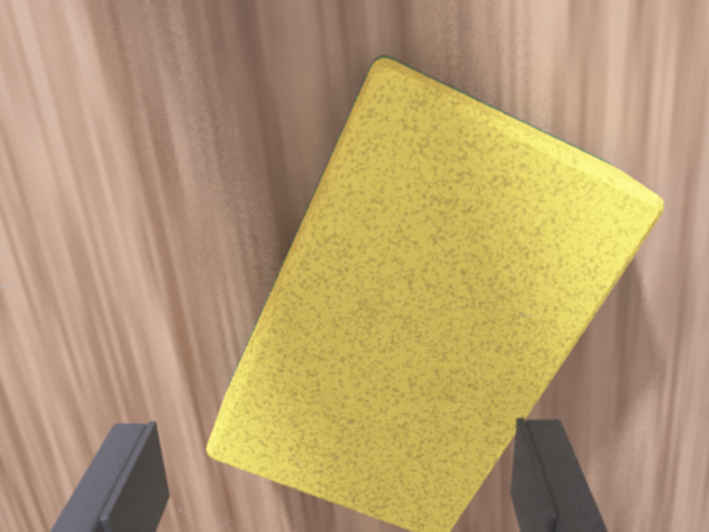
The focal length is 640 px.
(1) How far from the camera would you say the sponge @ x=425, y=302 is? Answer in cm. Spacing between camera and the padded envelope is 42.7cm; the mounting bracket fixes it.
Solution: 14.7 centimeters
